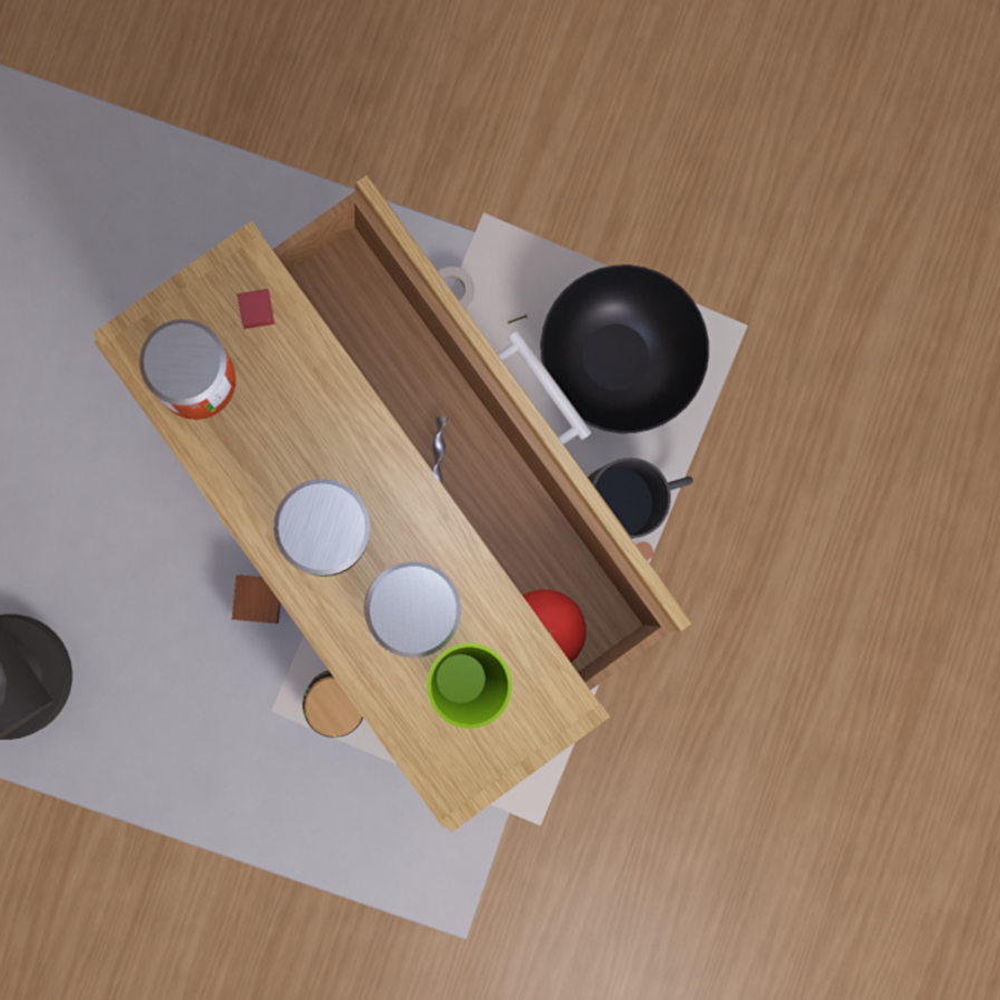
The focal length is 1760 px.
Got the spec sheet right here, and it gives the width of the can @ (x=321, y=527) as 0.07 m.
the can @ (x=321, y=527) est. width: 0.07 m
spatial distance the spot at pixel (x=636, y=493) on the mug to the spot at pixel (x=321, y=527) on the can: 0.74 m
